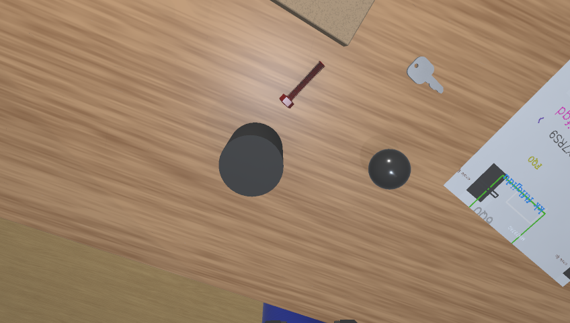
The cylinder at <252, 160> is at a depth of 271 millimeters.
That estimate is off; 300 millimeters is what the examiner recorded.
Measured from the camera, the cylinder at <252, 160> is 300 millimeters away.
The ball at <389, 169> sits 327 millimeters from the camera.
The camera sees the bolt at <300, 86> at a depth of 331 millimeters.
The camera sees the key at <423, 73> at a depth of 337 millimeters.
